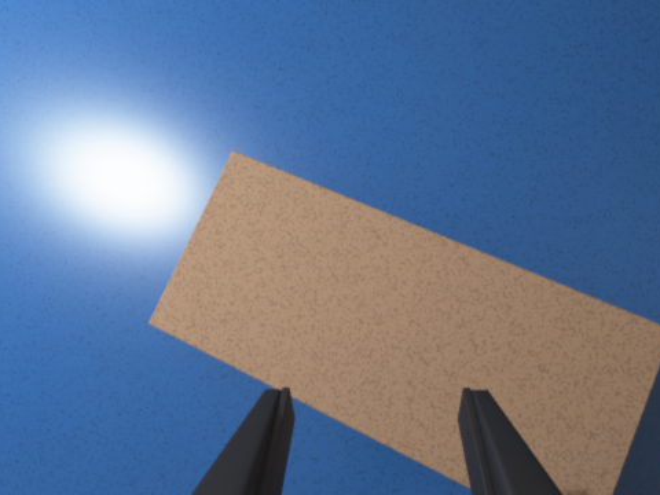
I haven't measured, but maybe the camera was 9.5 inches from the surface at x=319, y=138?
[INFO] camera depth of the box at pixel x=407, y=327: 7.9 inches
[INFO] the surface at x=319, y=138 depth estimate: 9.7 inches
